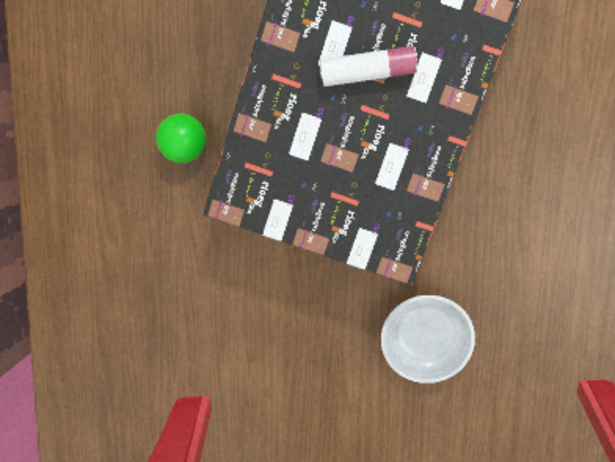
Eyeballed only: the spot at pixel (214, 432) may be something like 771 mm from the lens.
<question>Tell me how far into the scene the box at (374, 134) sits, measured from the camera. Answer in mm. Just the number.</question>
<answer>418</answer>
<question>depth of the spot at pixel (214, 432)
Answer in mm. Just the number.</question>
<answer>569</answer>
